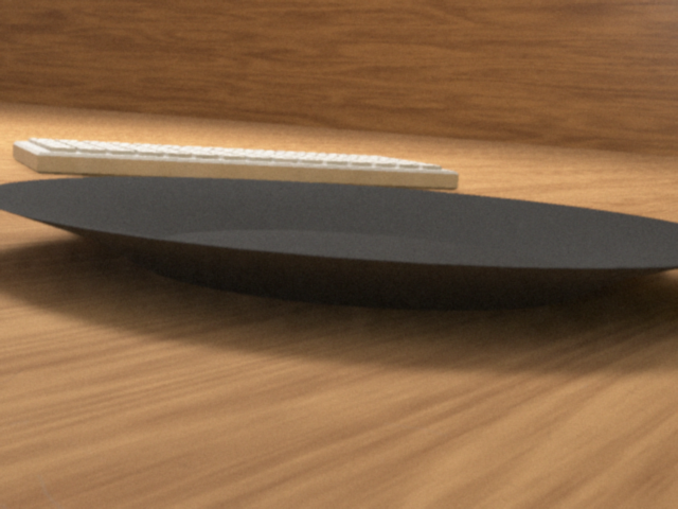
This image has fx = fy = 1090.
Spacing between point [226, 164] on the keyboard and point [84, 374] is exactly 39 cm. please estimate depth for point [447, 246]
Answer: About 30.4 cm.
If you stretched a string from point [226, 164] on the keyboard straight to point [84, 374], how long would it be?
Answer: 39 cm.
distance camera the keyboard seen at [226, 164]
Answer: About 53.5 cm.
